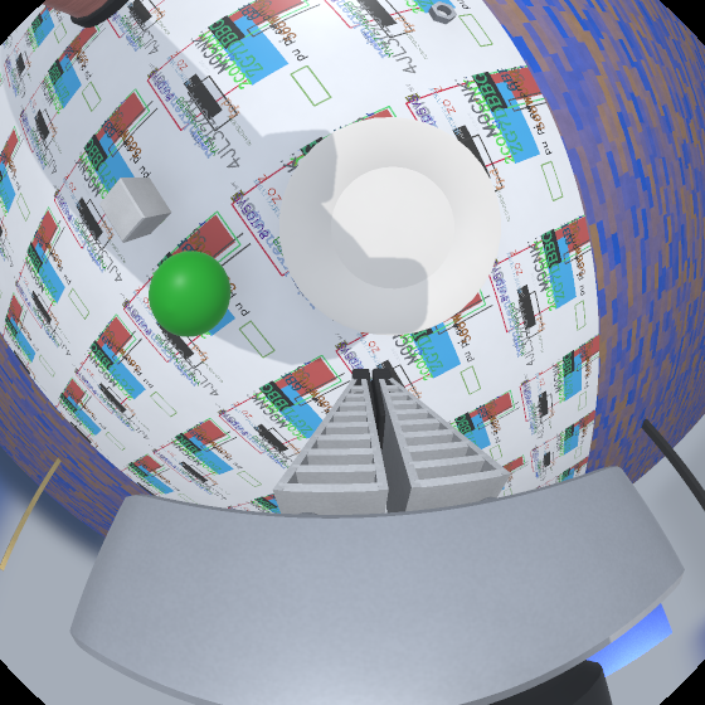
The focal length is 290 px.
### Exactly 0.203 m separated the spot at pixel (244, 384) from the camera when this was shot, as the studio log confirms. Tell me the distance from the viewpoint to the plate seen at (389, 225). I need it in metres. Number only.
0.152

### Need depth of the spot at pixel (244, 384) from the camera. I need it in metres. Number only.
0.203

